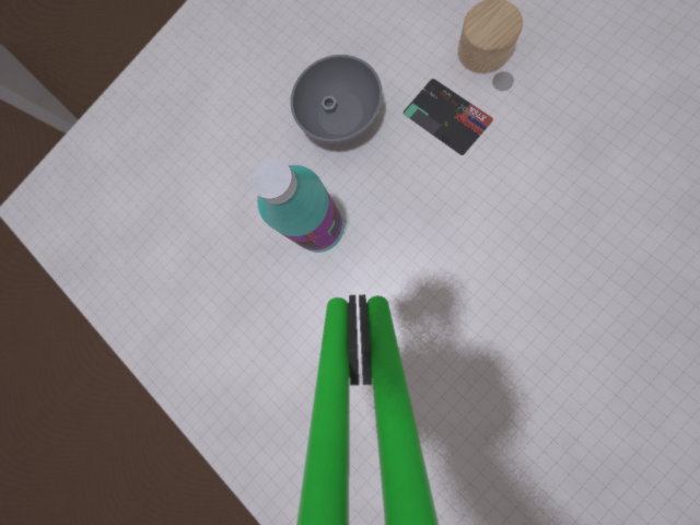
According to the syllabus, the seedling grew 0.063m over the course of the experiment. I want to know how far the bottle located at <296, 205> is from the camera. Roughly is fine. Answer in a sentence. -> The bottle located at <296, 205> sits about 0.26m away.
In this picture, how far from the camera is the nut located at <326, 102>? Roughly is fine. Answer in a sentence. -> It's 0.39m away.
